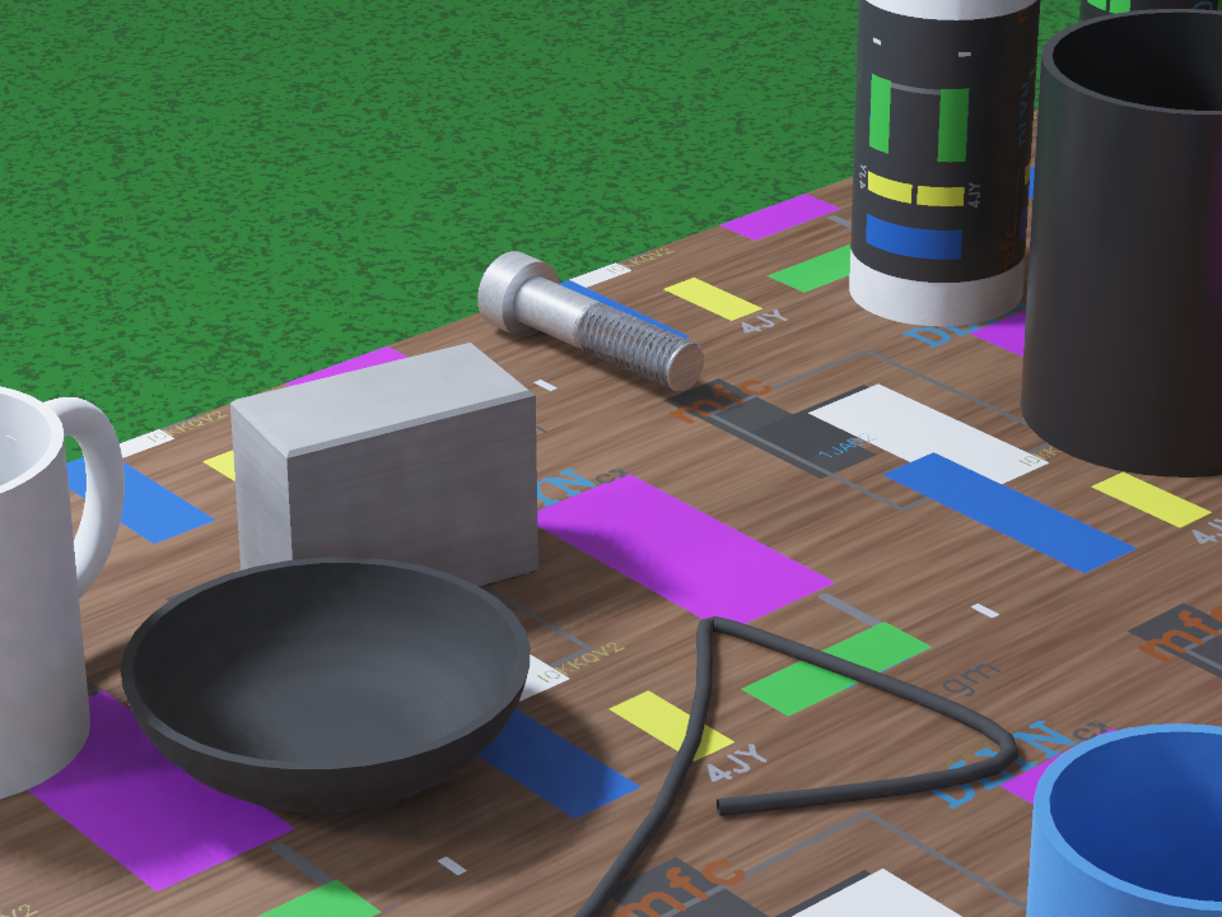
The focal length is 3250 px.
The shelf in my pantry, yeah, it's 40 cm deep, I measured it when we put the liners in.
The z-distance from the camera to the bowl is 83 cm.
